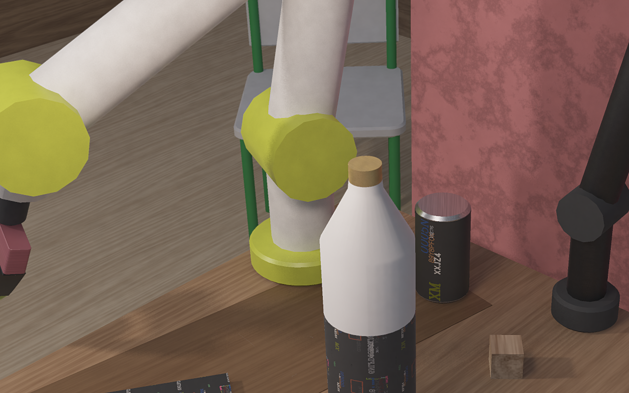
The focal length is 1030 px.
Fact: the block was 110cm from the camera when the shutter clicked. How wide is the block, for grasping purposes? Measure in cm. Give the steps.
Depth = 110.0 cm, as given
Endpoints: (489, 357), (523, 357)
Apparent size = 523 - 489 = 34 px
True size = depth × apparent size / focal length = 110.0 × 34 / 1030 = 3.6 cm
